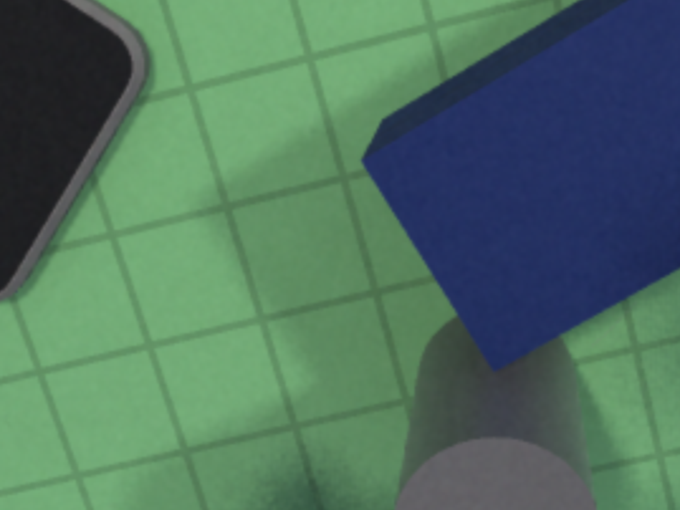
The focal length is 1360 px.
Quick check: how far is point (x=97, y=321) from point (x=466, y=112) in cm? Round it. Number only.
11
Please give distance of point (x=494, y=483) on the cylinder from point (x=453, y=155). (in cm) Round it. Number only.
6
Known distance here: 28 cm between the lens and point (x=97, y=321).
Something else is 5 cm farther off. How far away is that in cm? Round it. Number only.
33
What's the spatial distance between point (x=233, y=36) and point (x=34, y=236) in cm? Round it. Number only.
5
